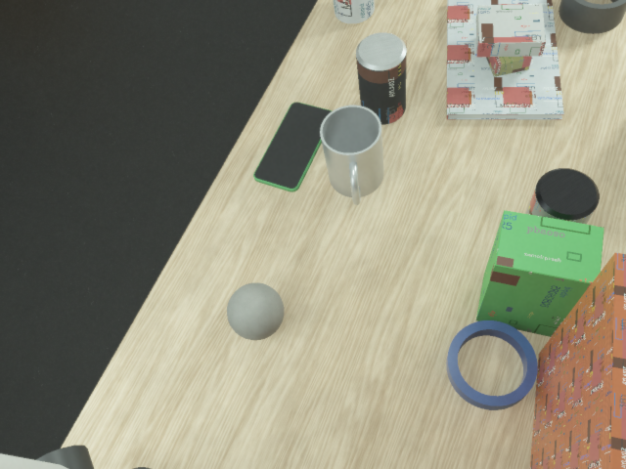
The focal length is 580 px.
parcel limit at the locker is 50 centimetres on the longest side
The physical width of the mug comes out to 7 centimetres.
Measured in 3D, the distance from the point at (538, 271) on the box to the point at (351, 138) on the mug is 35 centimetres.
